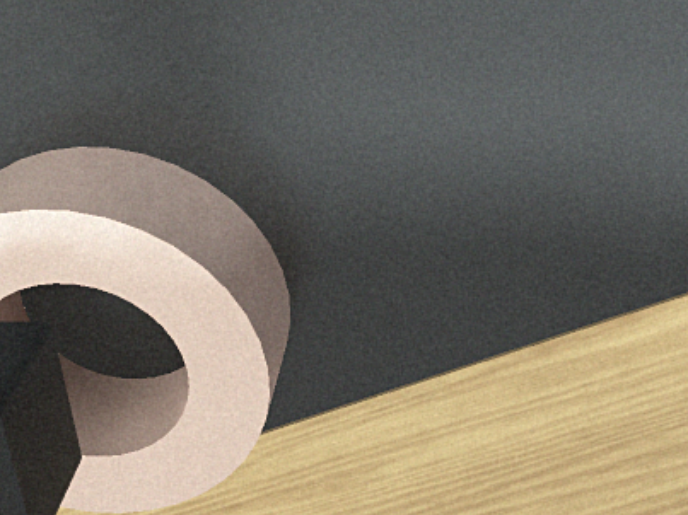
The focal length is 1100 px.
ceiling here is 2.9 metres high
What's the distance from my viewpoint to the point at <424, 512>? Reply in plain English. Roughly 1.278 metres.
